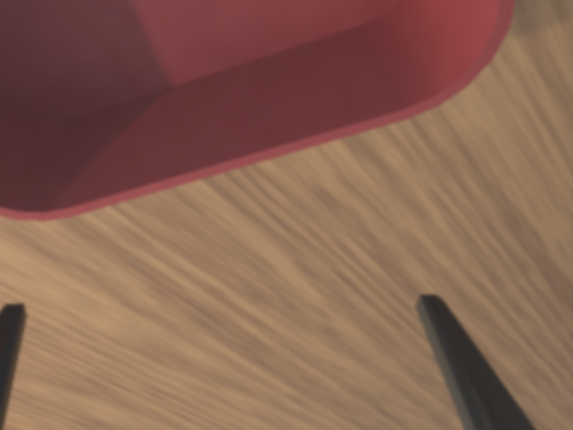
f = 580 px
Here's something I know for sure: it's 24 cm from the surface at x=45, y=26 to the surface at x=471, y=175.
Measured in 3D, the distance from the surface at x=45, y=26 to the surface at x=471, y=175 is 24 cm.
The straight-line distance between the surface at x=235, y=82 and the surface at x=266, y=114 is 2.9 cm.
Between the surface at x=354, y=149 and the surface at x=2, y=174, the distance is 17.6 cm.
